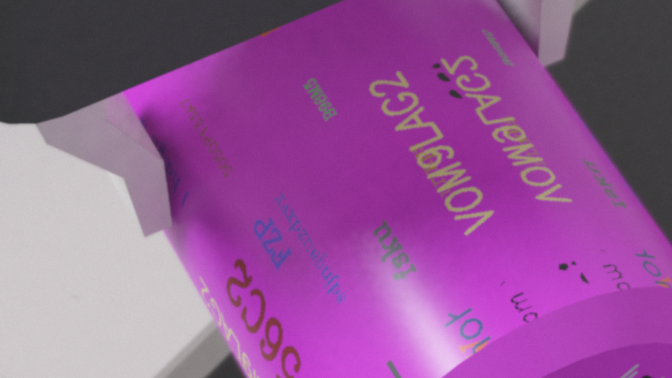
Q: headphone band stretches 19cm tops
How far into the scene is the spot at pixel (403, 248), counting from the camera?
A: Roughly 42.2cm.
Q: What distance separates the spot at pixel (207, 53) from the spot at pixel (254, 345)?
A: The distance is about 5.7cm.
